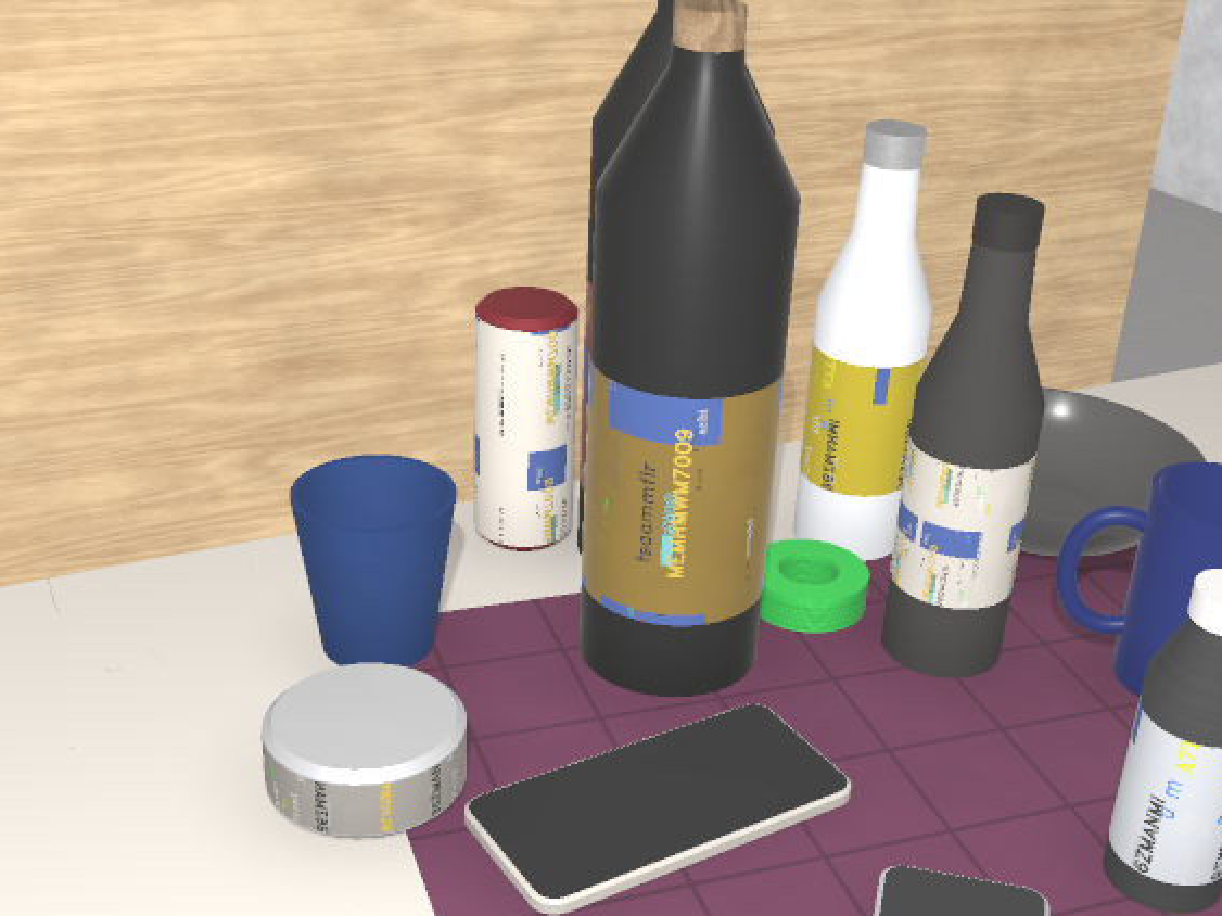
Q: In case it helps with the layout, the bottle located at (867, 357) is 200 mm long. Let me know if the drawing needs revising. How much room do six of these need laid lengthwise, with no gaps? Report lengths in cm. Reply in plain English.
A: That comes to 120 centimetres.
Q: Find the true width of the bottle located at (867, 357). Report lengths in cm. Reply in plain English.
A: 5 centimetres wide.
